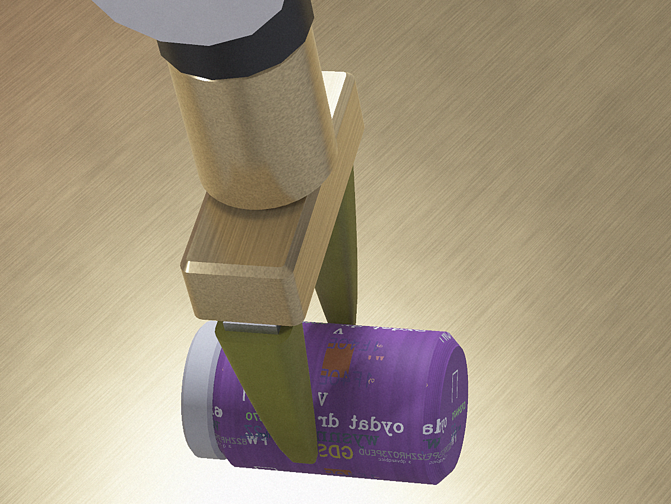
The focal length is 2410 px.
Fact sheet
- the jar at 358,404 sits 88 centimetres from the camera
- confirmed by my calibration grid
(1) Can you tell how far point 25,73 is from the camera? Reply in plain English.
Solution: The depth is 118.4 centimetres.
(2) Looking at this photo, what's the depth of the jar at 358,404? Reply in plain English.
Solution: 88 centimetres.
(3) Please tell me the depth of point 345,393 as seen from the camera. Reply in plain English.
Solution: 88.2 centimetres.
